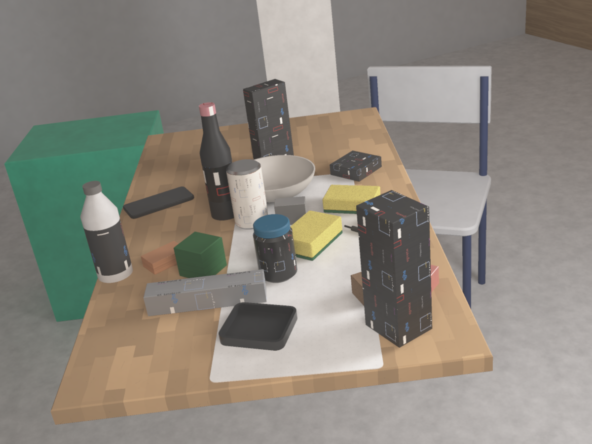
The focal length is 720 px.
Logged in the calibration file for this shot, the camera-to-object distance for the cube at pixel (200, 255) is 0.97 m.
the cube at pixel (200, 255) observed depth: 0.97 m.
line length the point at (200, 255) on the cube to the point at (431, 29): 3.68 m.
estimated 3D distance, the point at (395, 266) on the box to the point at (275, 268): 0.23 m.
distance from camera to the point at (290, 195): 1.16 m.
